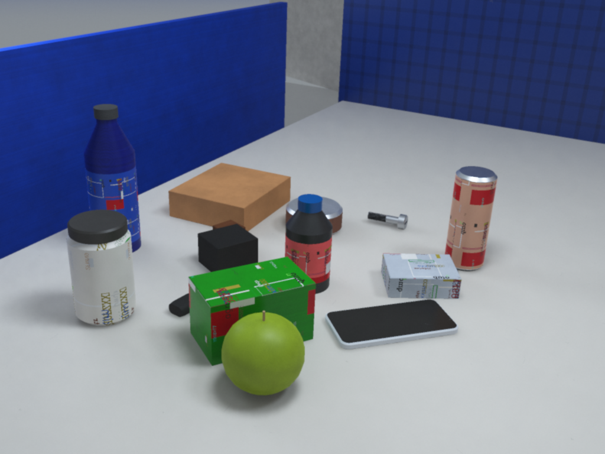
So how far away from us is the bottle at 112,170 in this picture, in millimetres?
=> Approximately 875 mm
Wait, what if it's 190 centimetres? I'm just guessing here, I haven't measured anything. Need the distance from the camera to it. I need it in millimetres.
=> Approximately 875 mm
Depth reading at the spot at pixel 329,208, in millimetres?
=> Approximately 1011 mm
